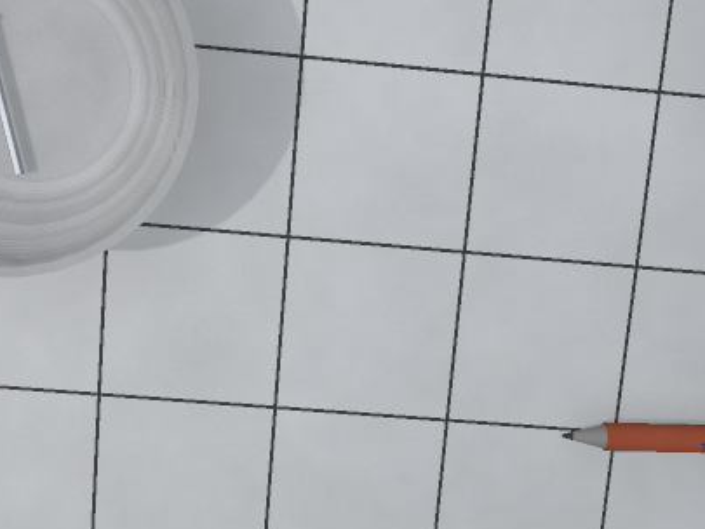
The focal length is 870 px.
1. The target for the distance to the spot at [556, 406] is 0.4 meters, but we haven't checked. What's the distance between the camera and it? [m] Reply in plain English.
Maybe 0.292 metres.
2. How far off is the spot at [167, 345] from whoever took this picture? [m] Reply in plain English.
Depth: 0.292 metres.
